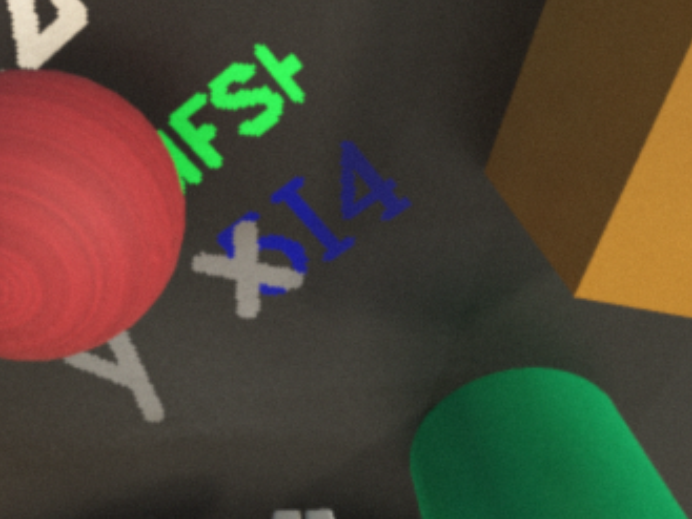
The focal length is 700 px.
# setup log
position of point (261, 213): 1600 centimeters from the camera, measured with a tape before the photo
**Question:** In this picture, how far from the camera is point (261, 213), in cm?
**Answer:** Roughly 12.8 centimeters. The 1600 centimeters figure must have the wrong number or unit.

